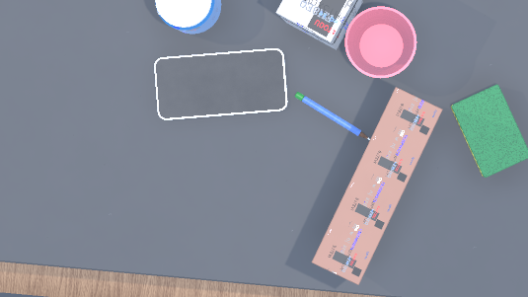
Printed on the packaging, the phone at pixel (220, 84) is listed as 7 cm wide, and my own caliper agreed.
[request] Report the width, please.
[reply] That's given as 7 cm.
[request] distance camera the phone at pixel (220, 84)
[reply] The depth is 206 cm.
